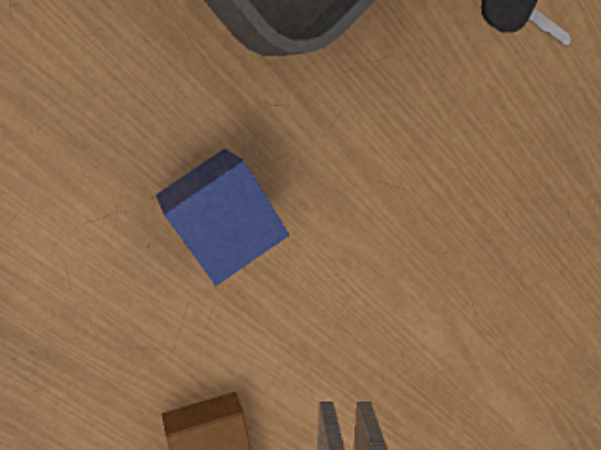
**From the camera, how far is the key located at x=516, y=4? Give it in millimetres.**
266

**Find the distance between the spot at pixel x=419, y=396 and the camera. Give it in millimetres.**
316

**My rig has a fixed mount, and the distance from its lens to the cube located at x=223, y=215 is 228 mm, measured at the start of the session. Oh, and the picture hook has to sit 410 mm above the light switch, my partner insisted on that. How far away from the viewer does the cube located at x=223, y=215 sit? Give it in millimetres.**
228

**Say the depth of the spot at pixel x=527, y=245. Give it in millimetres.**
343

